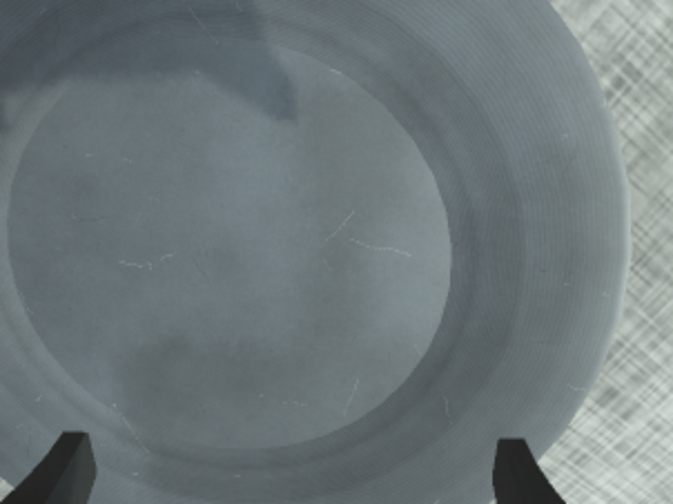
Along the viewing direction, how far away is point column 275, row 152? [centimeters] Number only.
21.6

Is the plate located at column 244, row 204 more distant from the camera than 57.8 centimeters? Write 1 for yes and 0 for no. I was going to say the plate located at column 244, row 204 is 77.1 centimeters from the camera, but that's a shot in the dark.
0

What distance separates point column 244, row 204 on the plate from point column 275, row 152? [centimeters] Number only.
1.9

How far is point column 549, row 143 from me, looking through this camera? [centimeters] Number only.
20.1

